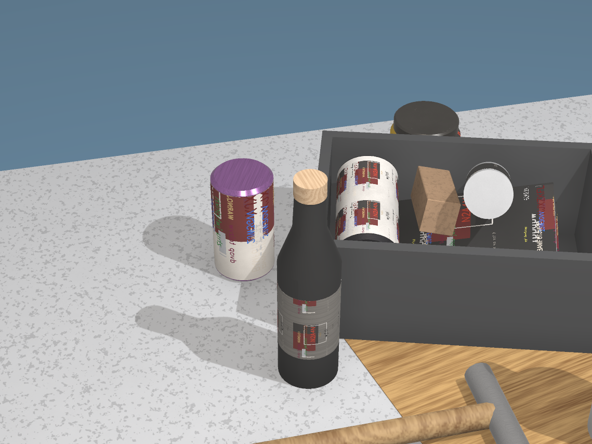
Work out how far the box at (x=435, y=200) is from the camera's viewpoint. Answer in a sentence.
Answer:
That's 1156 mm.
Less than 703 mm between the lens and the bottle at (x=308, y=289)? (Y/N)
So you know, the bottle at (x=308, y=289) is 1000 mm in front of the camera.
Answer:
N
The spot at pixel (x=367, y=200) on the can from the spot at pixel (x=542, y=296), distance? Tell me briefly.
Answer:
191 mm
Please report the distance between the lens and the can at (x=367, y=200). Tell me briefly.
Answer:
1132 mm from the camera.
